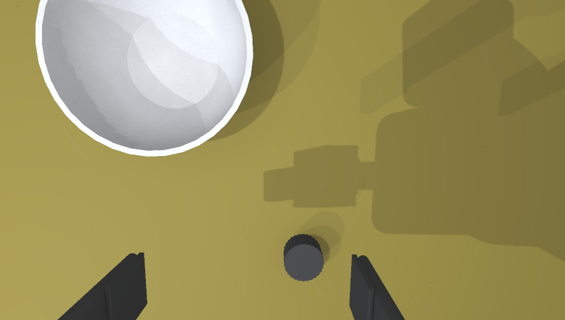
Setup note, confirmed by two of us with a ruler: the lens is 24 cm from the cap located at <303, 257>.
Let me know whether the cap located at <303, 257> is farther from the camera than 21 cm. Yes.
